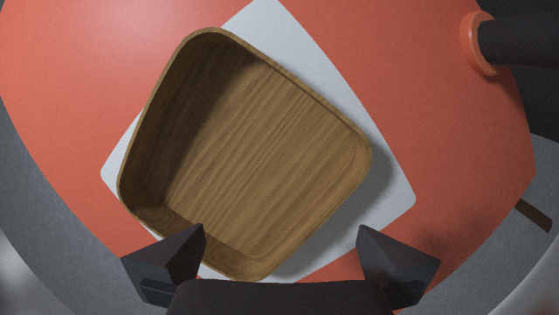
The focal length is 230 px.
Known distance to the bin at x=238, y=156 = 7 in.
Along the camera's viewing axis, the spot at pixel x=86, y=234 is 37.2 in out.
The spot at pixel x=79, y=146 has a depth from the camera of 7 in.
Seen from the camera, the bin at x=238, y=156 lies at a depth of 7 in.
